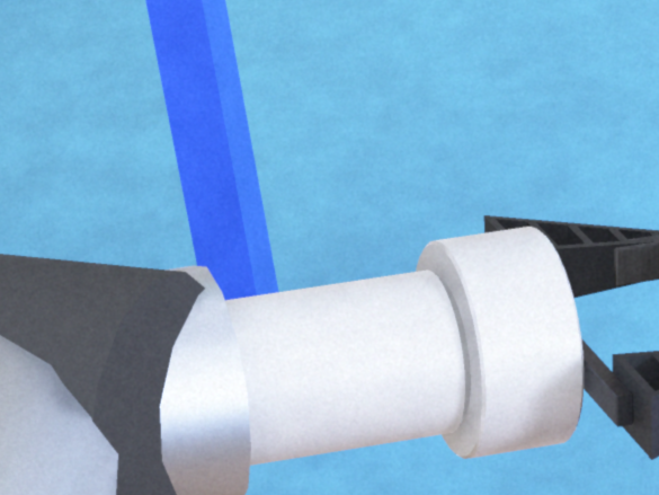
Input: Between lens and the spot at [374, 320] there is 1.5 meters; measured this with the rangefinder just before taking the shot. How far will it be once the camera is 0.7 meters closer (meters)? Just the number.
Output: 0.8
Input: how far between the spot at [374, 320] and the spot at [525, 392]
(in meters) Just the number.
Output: 0.06
